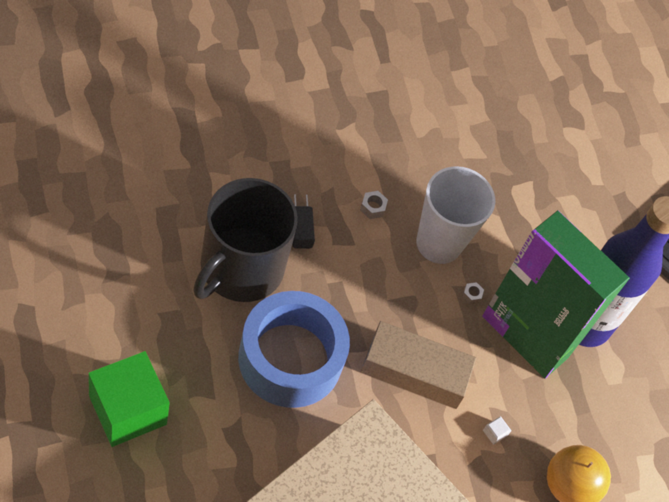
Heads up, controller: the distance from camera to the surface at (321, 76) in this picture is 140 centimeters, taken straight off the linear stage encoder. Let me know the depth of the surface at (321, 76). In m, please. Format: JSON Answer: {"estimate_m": 1.4}
